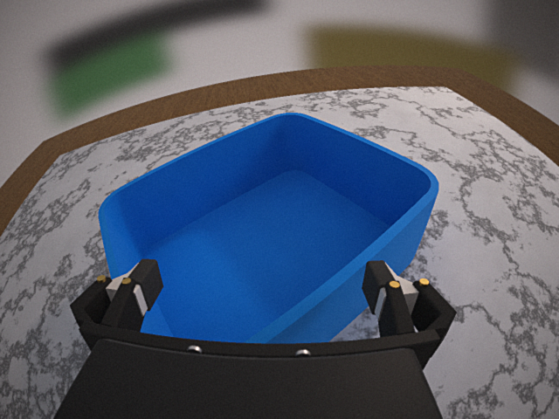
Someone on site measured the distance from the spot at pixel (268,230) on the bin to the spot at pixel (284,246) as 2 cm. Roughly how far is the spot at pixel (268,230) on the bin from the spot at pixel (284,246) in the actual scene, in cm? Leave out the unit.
2
